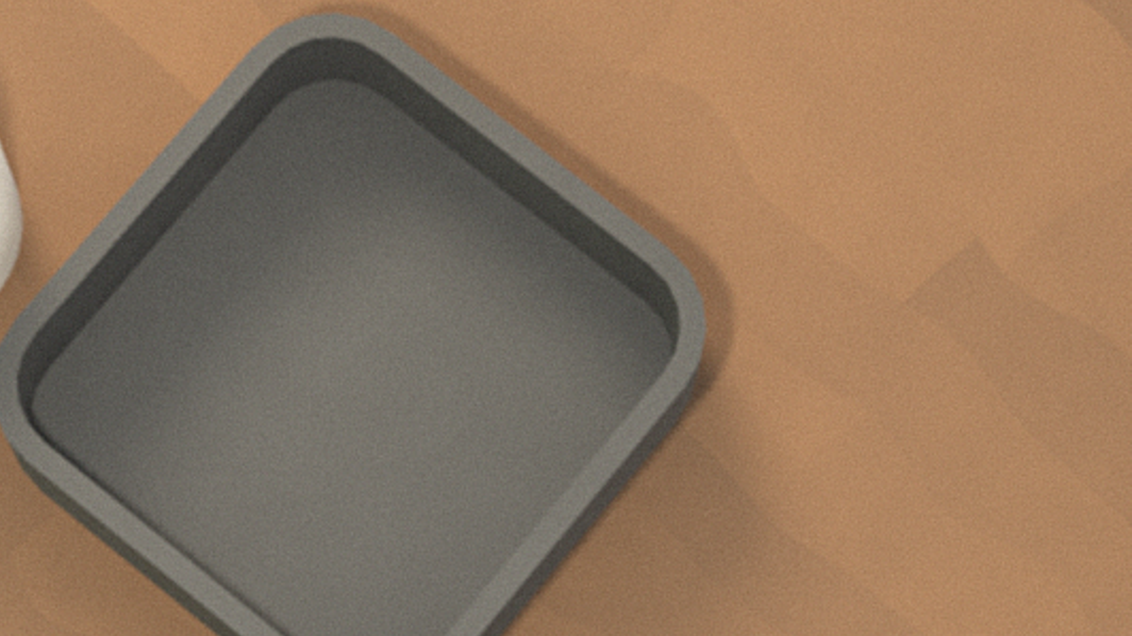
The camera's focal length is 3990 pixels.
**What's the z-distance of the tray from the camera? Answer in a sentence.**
That's 115.3cm.

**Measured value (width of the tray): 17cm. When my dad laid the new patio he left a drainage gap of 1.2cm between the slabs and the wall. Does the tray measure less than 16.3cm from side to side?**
no

